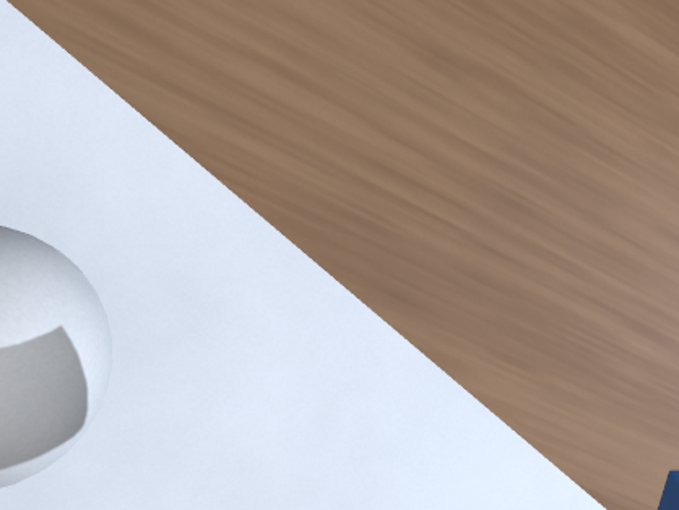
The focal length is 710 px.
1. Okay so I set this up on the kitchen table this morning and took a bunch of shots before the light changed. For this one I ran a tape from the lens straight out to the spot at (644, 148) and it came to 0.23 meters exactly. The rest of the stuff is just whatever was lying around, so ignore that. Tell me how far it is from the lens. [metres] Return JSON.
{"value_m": 0.23}
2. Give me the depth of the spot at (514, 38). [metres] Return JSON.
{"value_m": 0.215}
